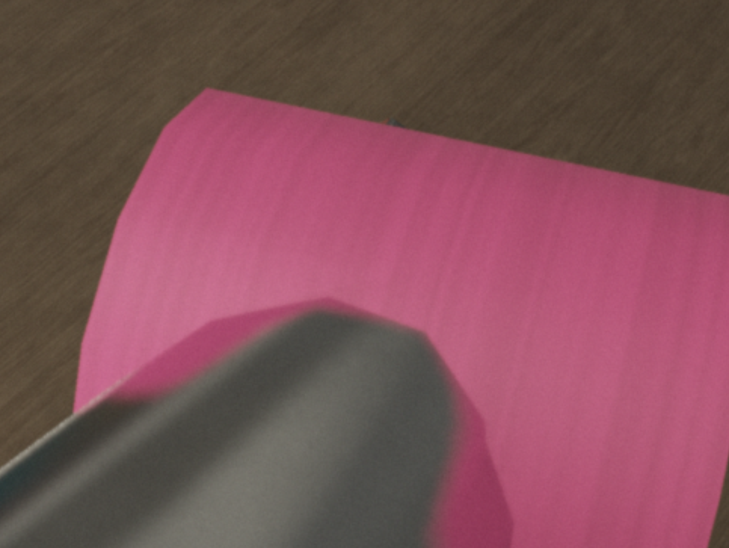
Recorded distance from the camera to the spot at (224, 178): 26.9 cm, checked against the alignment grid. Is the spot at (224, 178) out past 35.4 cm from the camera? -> no
